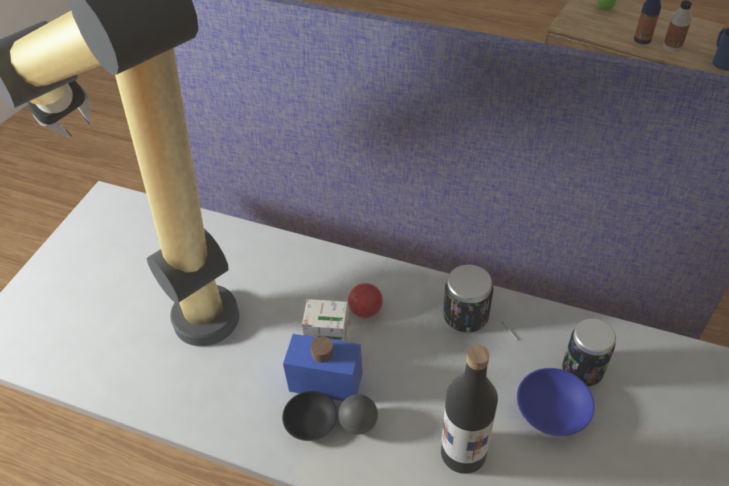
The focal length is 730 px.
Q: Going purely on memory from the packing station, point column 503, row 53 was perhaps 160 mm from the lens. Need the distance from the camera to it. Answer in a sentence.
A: The camera sees point column 503, row 53 at a depth of 1350 mm.
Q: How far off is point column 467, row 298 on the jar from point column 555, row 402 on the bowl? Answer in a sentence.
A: Going straight from point column 555, row 402 on the bowl to point column 467, row 298 on the jar covers 234 mm.
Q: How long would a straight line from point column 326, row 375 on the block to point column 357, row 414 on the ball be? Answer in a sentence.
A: As the crow flies, point column 326, row 375 on the block to point column 357, row 414 on the ball is 86 mm.
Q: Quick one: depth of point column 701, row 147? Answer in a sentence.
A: Point column 701, row 147 is at a depth of 1343 mm.
